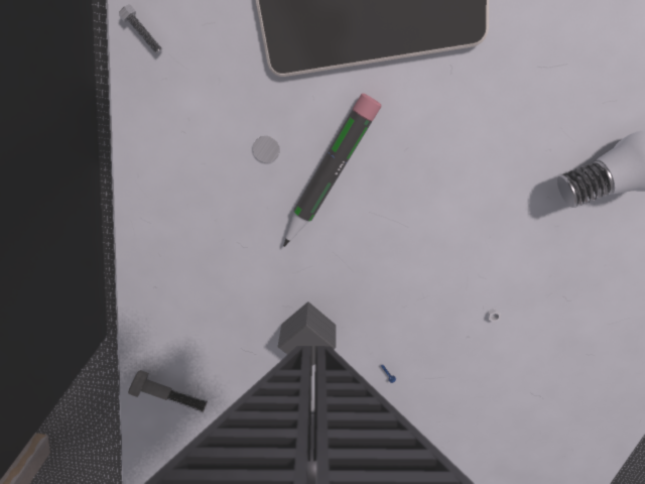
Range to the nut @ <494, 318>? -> 38 cm
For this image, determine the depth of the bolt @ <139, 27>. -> 28 cm
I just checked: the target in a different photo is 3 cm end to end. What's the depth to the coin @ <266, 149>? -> 32 cm
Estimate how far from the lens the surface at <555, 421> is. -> 44 cm
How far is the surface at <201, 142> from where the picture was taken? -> 32 cm
